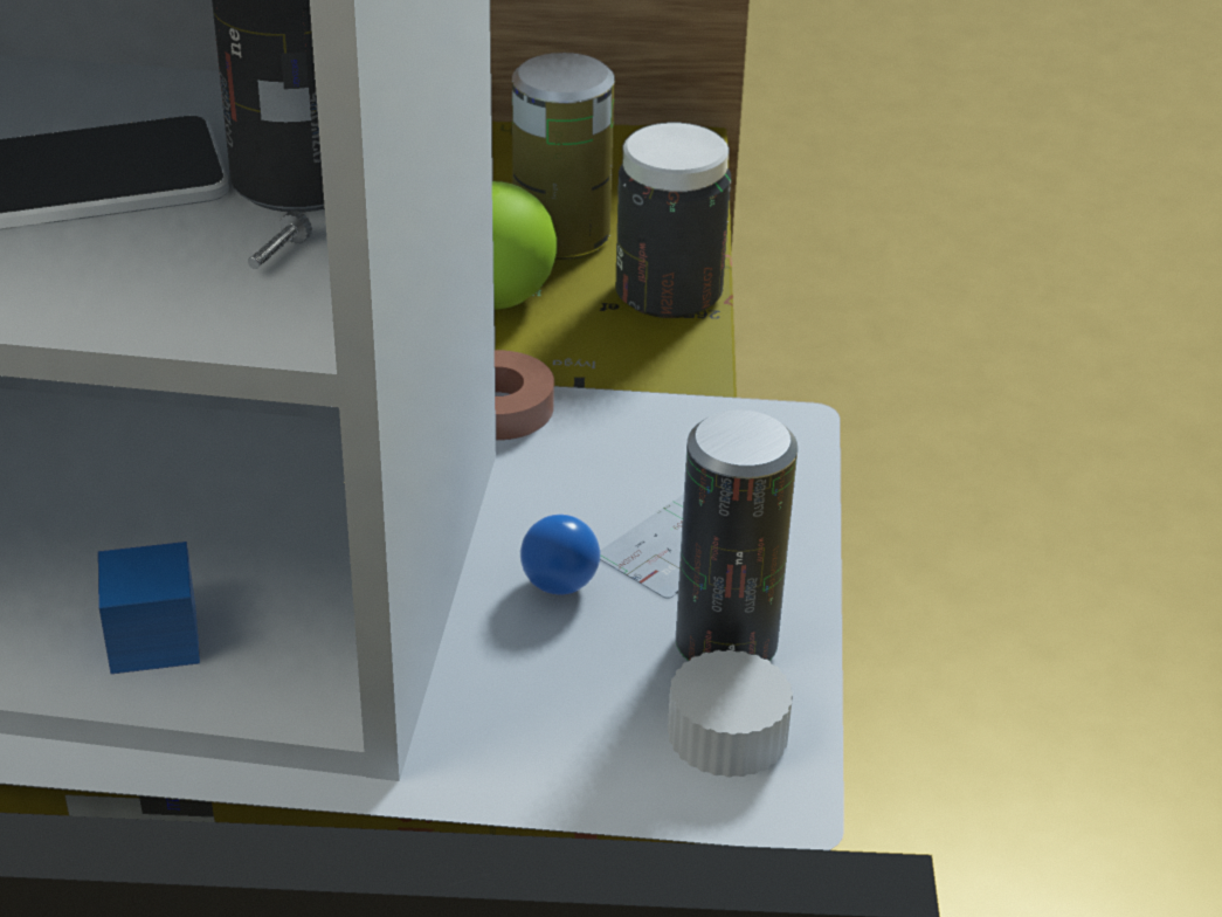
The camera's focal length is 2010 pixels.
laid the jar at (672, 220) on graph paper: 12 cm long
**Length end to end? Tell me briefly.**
It's 12 cm long.

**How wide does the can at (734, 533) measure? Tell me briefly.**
5.1 cm wide.

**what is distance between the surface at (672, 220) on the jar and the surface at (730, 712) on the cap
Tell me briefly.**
I get 39.2 cm.

